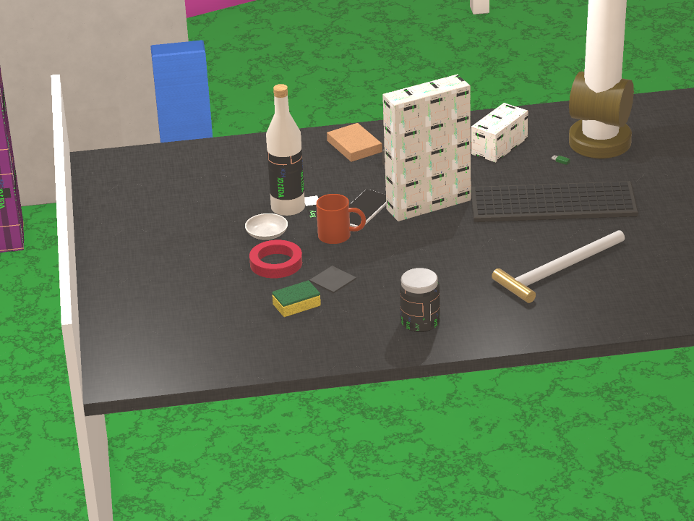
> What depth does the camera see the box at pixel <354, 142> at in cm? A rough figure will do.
I'd say 478 centimeters.
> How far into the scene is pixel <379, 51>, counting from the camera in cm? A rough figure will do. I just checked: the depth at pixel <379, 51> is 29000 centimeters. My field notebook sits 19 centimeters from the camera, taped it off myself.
Roughly 705 centimeters. The 29000 centimeters figure must have the wrong number or unit.
